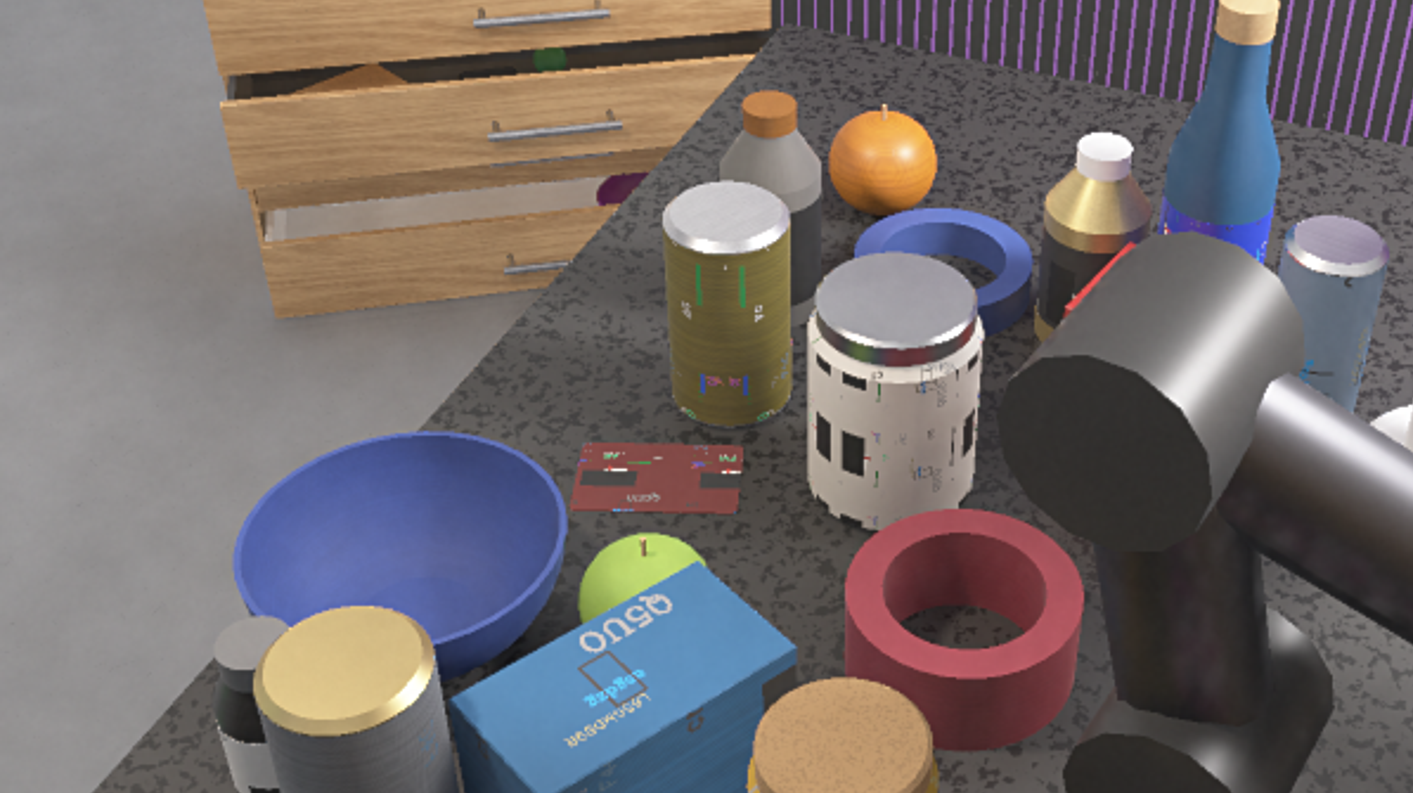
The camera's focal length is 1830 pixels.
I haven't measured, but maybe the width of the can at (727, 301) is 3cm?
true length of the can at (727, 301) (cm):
13
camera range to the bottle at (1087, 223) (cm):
101
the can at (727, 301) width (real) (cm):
6
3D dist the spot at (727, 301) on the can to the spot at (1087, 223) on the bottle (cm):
21
